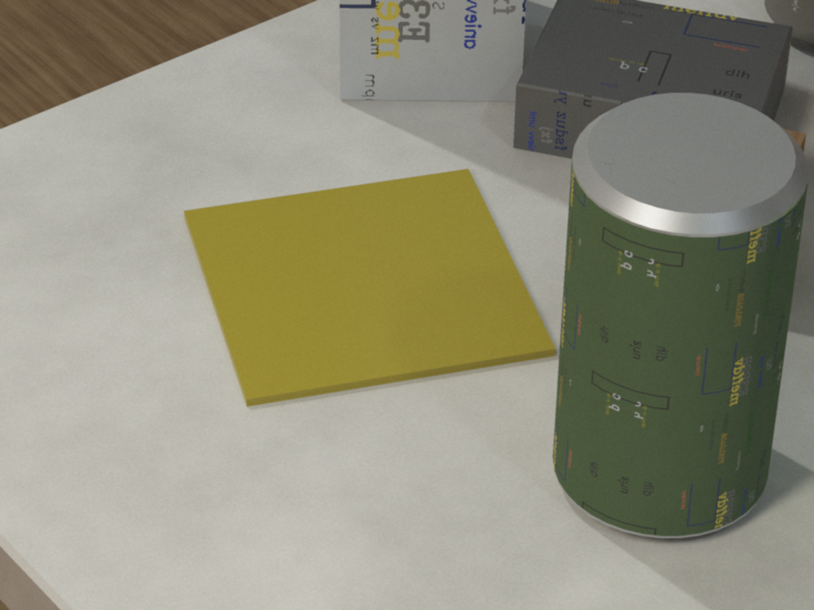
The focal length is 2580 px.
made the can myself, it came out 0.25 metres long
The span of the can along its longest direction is 0.25 metres.
